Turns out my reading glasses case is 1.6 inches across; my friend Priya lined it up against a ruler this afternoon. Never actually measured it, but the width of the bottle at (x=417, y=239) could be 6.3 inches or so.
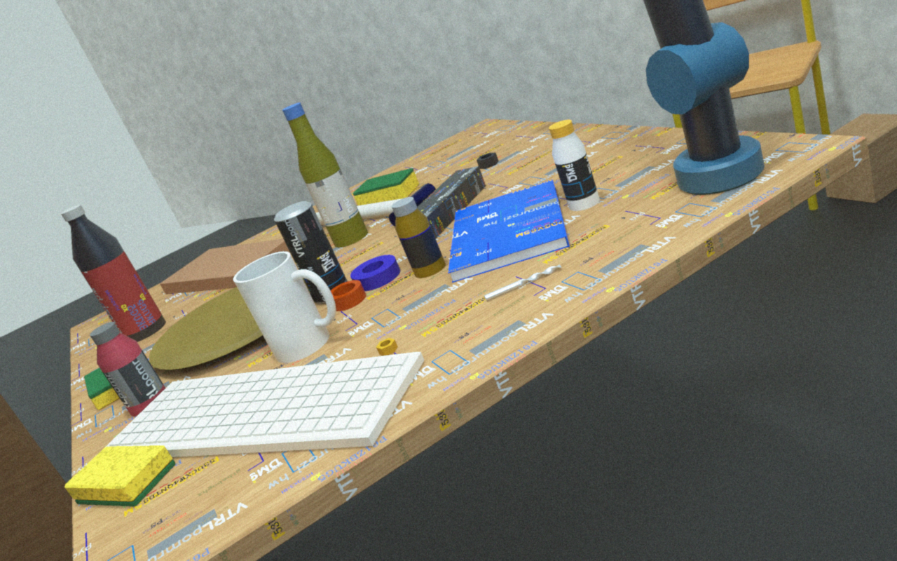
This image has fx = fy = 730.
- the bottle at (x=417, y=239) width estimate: 1.7 inches
